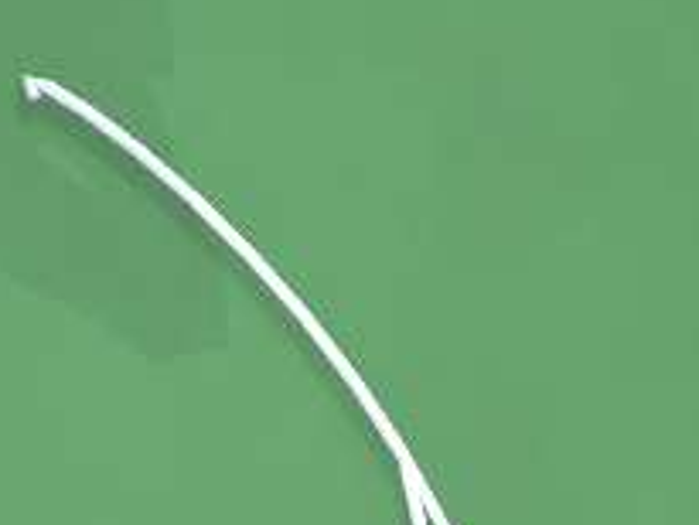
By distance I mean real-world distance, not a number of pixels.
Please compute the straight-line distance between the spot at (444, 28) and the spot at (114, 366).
135 millimetres

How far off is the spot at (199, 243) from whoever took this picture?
257 millimetres

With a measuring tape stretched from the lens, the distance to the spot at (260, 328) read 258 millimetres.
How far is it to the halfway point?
129 millimetres

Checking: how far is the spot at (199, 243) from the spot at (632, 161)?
133 millimetres

